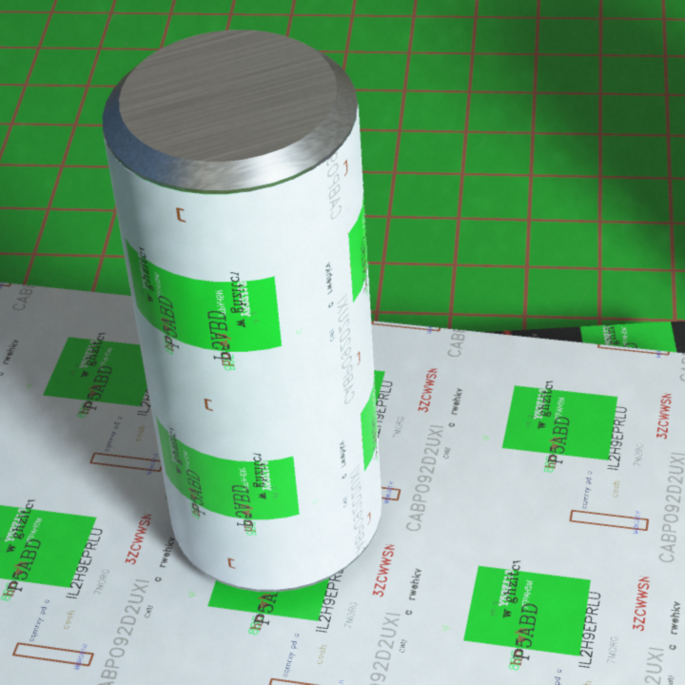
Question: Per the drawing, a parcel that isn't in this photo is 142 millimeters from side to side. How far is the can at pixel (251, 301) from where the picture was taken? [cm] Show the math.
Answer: Real span ≈ 5.1 cm
Edge pixels: (138, 330), (369, 290)
Apparent span = √((369 - 138)² + (330 - 290)²) = 234 px
Focal length ≈ 1930 px
Distance from the camera = focal length × real span / apparent span = 1930 × 5.1 / 234 = 42.1 cm
